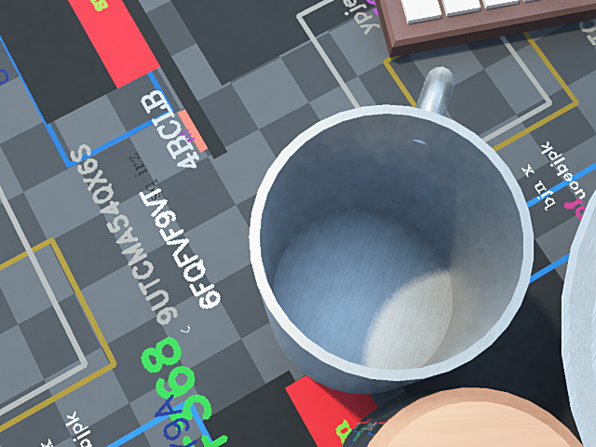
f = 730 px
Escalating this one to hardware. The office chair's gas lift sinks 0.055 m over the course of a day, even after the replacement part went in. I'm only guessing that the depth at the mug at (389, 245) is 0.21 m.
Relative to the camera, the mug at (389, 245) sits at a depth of 0.33 m.
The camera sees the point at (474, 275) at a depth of 0.28 m.
